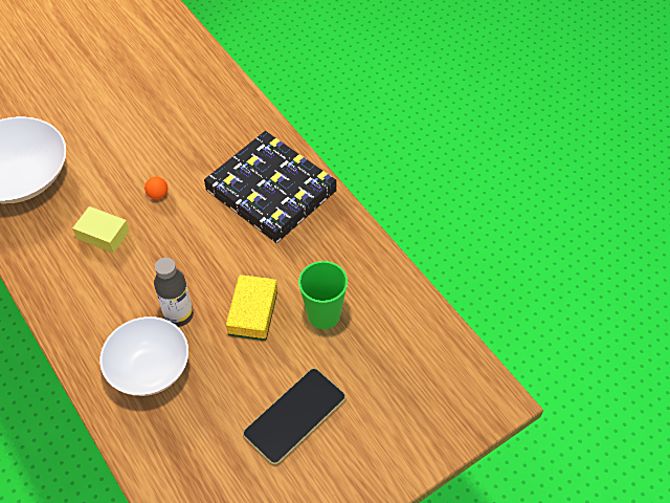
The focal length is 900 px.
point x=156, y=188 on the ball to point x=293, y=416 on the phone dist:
0.5 m
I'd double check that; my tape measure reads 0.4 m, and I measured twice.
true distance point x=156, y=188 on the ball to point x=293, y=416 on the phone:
0.4 m
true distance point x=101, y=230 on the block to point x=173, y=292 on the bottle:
0.2 m
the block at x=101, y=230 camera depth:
1.3 m
